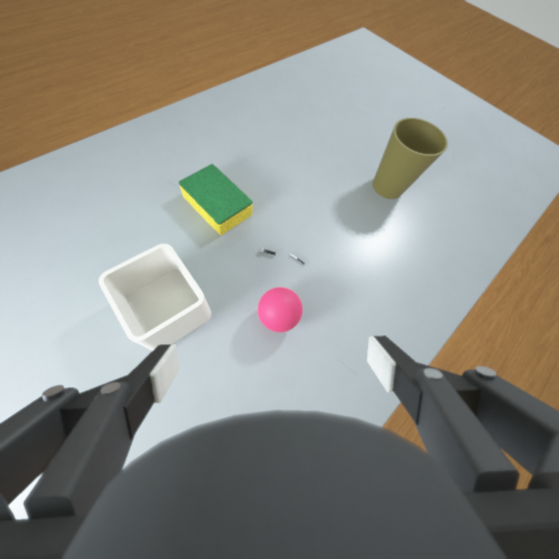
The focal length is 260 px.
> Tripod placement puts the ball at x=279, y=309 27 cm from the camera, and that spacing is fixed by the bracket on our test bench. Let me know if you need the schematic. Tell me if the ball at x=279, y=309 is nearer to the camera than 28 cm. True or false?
True.
